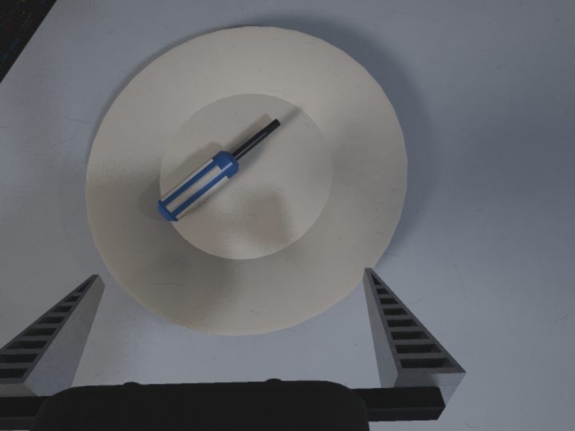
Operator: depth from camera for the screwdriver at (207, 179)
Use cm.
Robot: Seen from the camera, the screwdriver at (207, 179) lies at a depth of 19.5 centimeters.
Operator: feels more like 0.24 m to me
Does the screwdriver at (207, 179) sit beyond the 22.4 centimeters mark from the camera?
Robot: No
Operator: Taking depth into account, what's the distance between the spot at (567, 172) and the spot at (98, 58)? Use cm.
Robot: The 3D distance between the spot at (567, 172) and the spot at (98, 58) comes to 29.8 centimeters.
